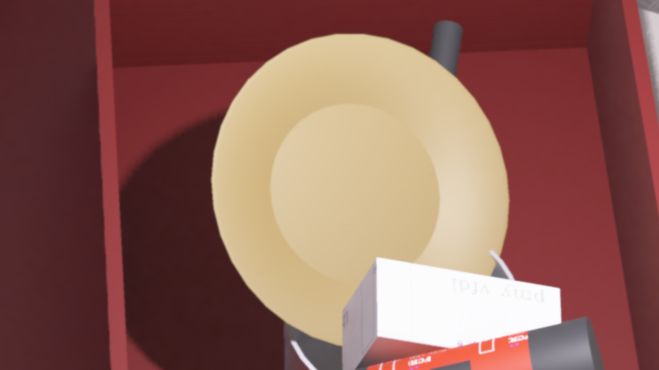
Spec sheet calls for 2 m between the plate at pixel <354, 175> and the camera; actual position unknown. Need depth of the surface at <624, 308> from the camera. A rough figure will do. 2.6 m
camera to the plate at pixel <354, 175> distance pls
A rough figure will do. 2.5 m
